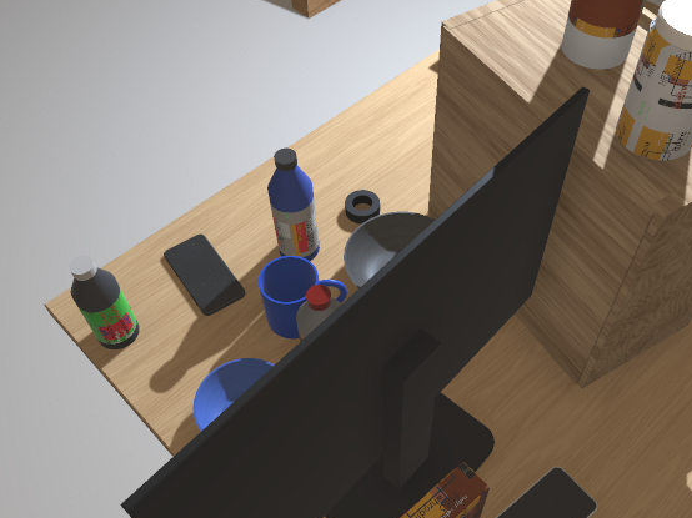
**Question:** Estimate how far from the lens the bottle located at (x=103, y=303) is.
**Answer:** The bottle located at (x=103, y=303) is at a depth of 94.2 cm.

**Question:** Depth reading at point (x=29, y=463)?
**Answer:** The camera is separated from point (x=29, y=463) by 187.8 cm.

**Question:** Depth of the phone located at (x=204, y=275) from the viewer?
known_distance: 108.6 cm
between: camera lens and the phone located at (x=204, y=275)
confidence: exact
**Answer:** The distance between the lens and the phone located at (x=204, y=275) is 108.6 cm.

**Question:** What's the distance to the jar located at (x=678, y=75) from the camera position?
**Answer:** The distance from the camera to the jar located at (x=678, y=75) is 64.8 cm.

